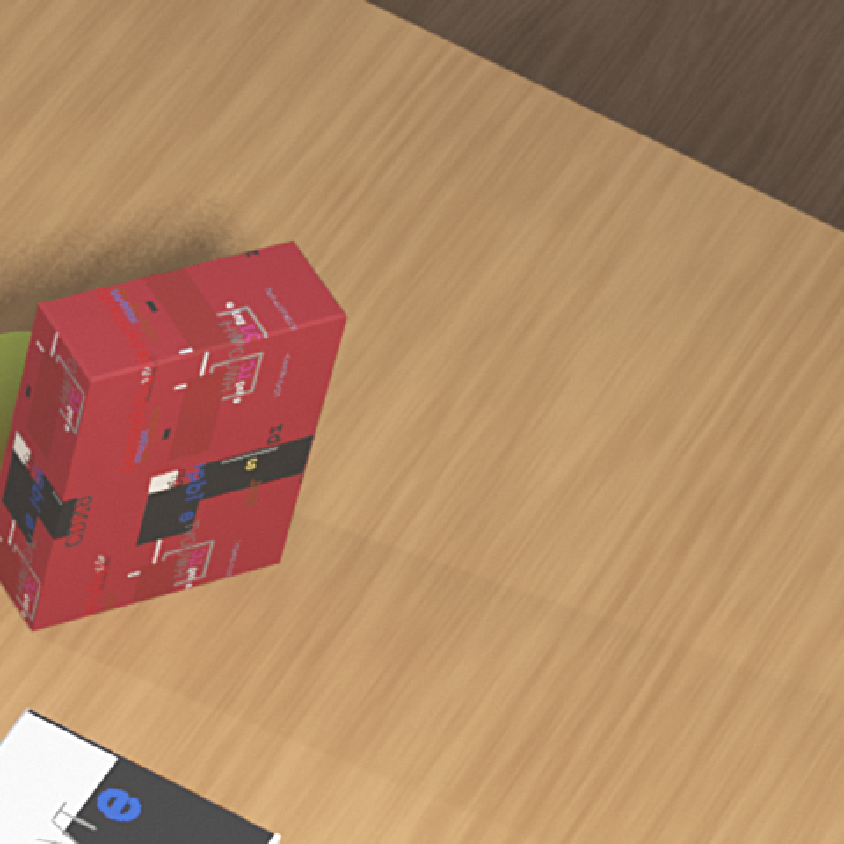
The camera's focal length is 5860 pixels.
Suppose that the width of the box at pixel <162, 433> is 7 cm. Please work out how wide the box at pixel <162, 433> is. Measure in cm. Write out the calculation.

True size = 7.0 cm, as given
There's nothing to calculate: the width is 7.0 cm.
